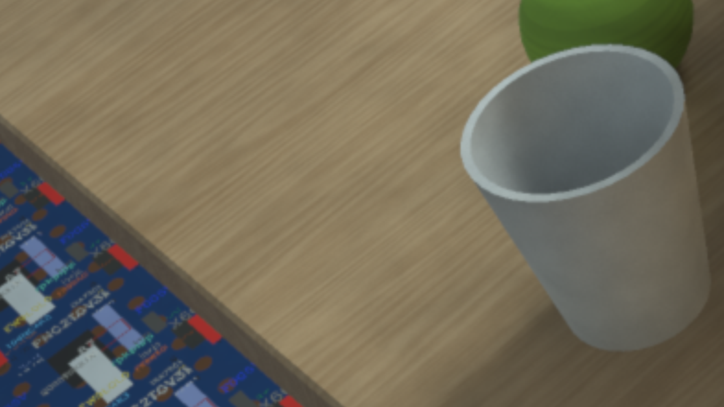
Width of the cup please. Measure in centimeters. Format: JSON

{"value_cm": 6}

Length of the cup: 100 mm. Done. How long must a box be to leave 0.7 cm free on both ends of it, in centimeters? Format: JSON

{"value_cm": 11.4}

